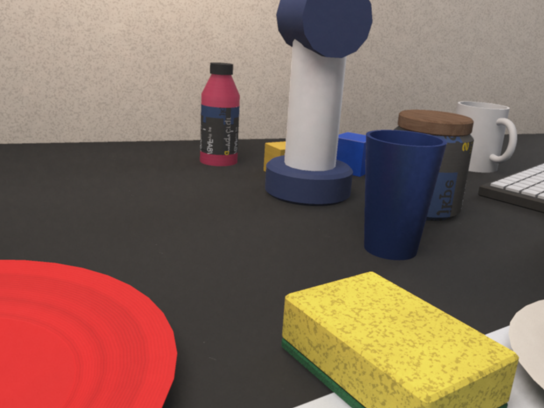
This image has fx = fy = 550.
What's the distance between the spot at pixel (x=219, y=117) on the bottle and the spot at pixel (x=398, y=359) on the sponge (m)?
0.498 metres
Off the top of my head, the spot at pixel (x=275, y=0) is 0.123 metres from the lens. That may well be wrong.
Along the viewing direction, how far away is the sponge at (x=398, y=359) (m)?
0.265 metres
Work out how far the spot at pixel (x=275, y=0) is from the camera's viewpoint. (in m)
0.846 metres
